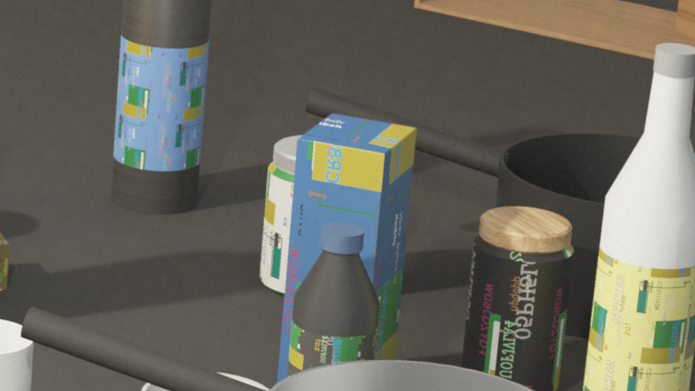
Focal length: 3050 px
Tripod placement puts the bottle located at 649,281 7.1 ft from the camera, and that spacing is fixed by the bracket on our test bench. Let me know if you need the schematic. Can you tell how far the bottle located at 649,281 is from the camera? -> 7.1 ft
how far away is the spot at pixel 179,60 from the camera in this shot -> 8.6 ft
